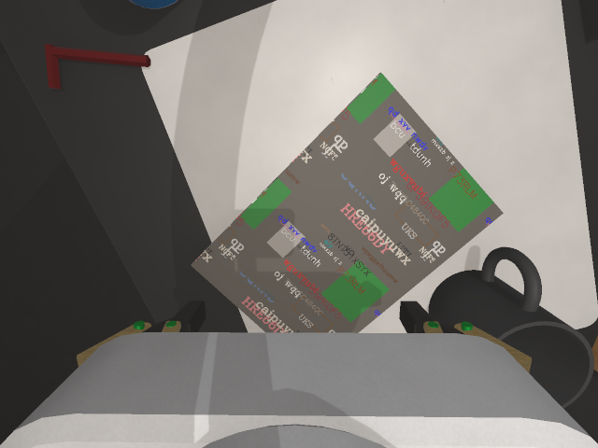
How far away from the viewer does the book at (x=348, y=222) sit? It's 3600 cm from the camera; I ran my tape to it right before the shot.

That 3600 cm doesn't fit this picture. I'd estimate 27.1 cm.

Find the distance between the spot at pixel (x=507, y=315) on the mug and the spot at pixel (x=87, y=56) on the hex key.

38.1 cm

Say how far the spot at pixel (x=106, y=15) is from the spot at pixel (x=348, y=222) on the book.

26.4 cm

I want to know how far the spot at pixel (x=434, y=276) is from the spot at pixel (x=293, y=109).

20.3 cm

